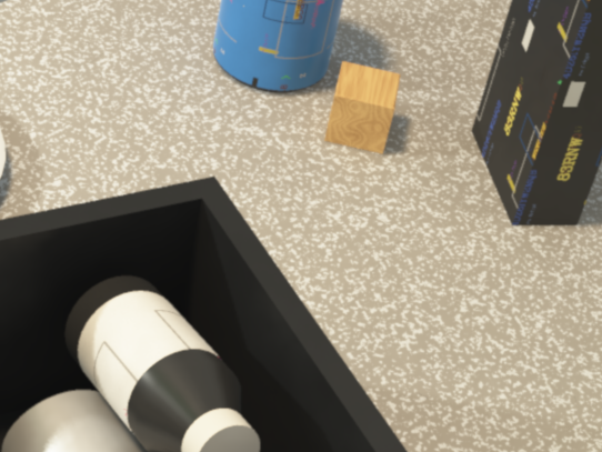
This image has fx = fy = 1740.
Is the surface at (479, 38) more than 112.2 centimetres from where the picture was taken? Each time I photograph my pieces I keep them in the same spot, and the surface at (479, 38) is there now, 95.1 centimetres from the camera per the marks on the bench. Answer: no
